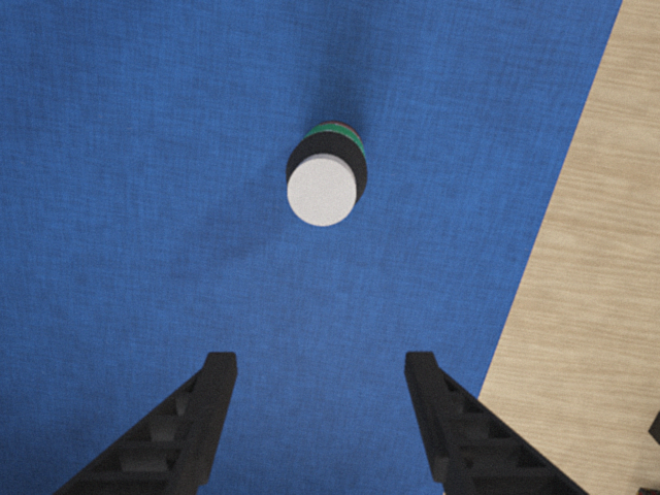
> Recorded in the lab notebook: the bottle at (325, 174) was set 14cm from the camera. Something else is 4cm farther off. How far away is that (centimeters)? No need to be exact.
18cm
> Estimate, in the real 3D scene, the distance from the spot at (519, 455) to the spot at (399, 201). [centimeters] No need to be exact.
19cm
